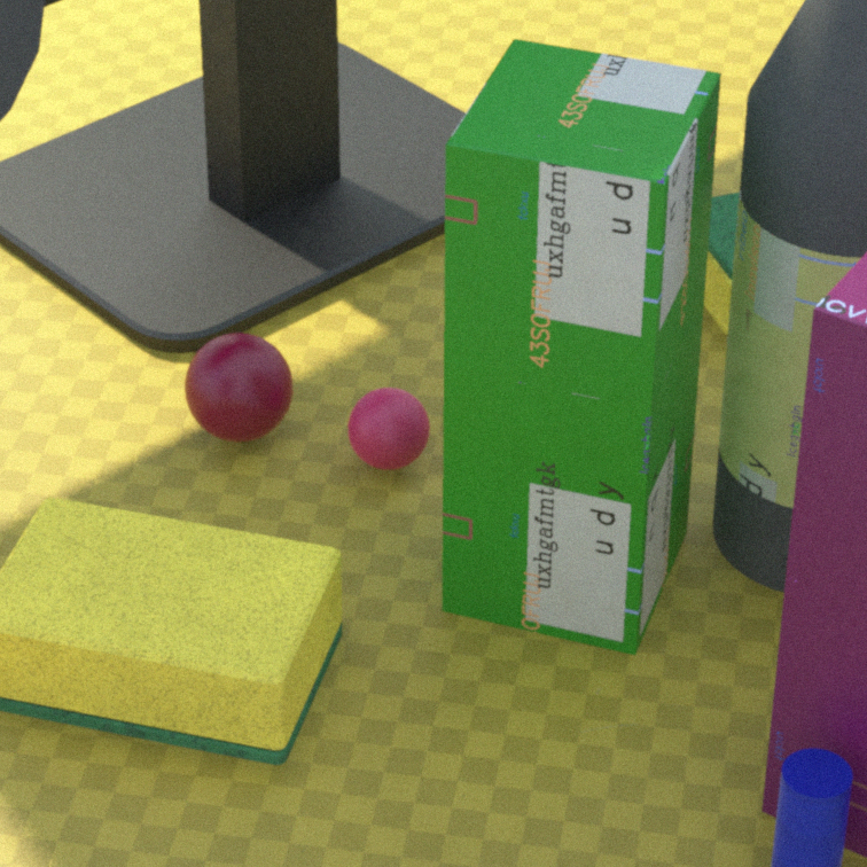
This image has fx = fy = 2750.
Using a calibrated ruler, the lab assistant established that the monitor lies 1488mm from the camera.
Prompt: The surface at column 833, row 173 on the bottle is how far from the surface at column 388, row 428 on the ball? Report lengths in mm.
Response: Straight line: 287mm.

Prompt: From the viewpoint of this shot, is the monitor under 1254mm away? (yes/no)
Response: No.

